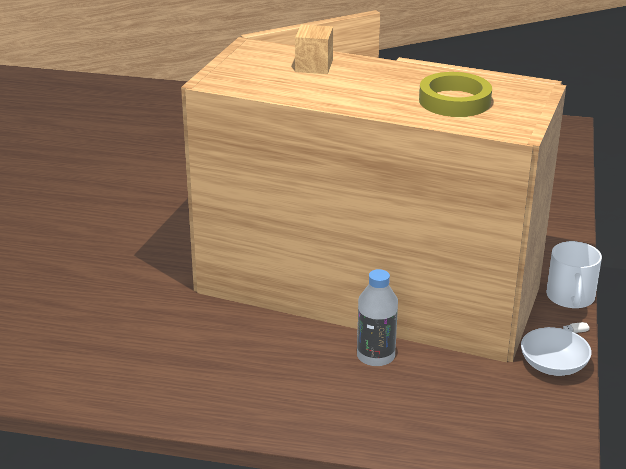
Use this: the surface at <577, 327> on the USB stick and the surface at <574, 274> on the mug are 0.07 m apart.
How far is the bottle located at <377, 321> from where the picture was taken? 1.33 m
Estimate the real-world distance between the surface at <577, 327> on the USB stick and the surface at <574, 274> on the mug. 0.07 m
